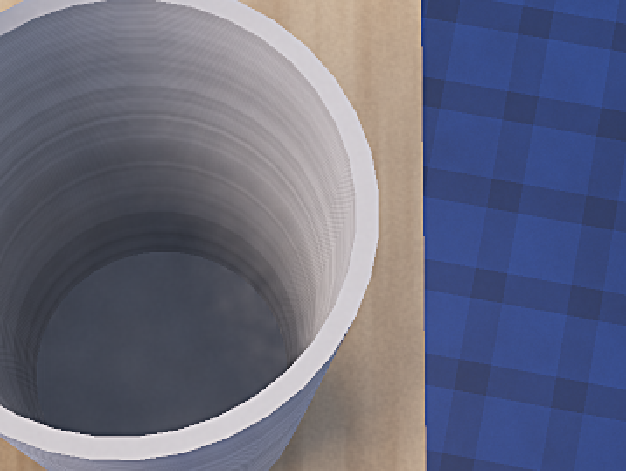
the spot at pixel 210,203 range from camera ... 14 in
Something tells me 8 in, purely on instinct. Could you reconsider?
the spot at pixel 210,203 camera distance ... 14 in
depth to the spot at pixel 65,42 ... 13 in
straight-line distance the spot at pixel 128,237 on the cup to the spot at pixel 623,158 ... 29 in
